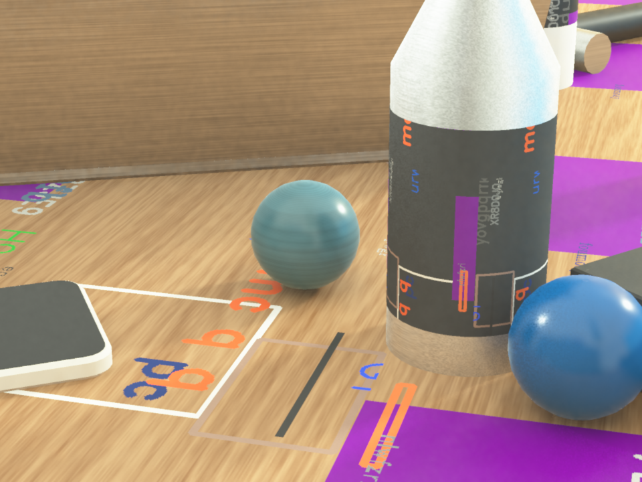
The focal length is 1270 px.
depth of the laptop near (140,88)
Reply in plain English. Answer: The depth is 59.4cm.
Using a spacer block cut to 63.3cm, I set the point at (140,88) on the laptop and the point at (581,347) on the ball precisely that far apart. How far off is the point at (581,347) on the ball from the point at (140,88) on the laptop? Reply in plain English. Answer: Straight line: 63.3cm.
